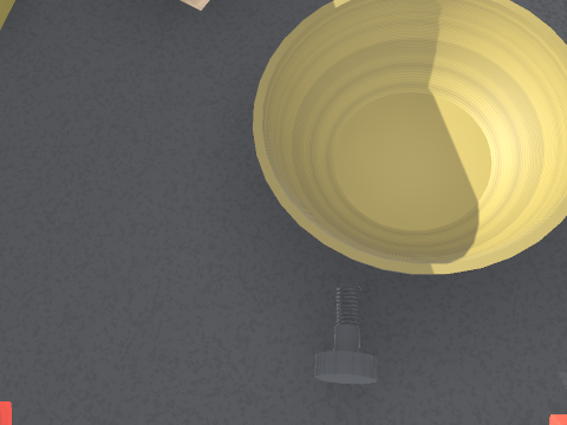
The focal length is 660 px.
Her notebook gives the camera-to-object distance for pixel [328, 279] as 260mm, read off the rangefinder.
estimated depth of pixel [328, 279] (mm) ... 260
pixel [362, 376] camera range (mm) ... 224
